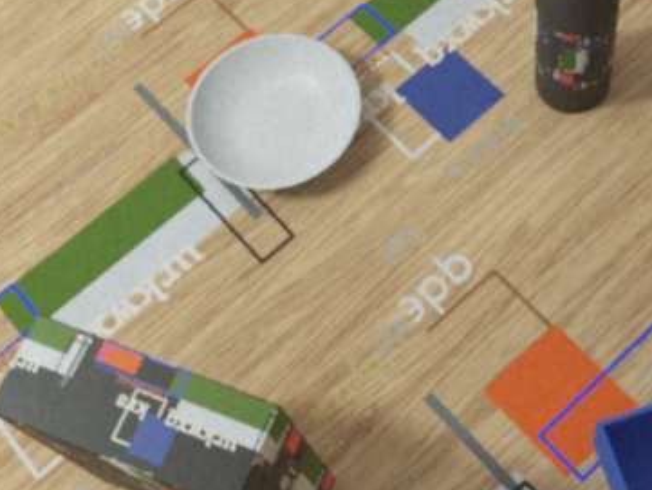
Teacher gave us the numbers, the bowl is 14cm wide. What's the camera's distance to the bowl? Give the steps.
Real size = 14.0 cm (your figure)
Opposite edges: (188, 111), (358, 111)
Apparent size = 358 − 188 = 170 px
Focal length ≈ 1180 px
Distance from the camera = focal length × real size / apparent size = 1180 × 14.0 / 170 = 97.2 cm
